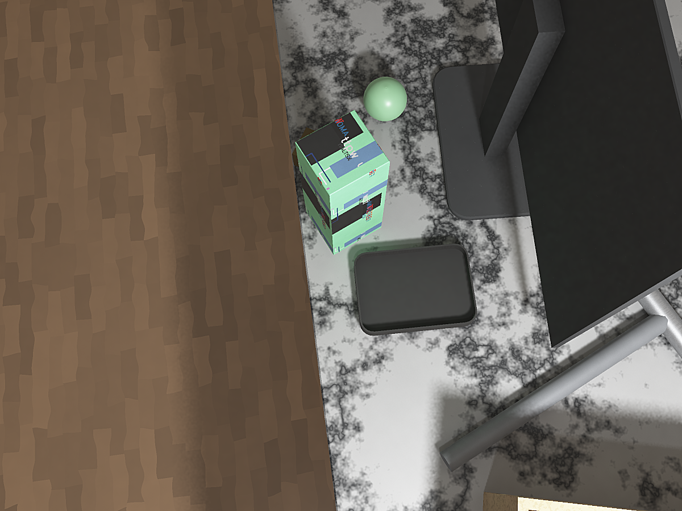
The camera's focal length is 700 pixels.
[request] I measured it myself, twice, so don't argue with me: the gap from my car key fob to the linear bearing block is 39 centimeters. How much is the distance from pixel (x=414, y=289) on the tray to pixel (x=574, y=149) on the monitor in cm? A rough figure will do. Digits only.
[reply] 28
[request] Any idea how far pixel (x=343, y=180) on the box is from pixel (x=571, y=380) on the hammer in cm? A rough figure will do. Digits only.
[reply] 36
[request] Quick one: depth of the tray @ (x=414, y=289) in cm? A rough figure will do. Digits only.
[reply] 87
